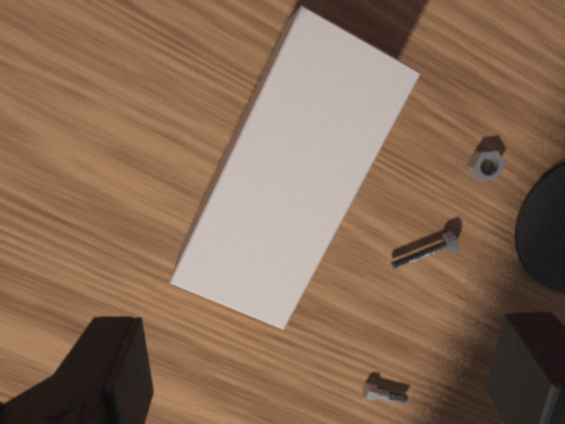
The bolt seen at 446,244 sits 0.276 m from the camera.
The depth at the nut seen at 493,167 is 0.272 m.
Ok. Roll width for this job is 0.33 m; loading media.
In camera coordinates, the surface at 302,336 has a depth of 0.289 m.
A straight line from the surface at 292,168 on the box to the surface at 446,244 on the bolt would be 0.114 m long.
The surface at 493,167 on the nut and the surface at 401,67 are 0.099 m apart.
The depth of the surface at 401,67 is 0.21 m.
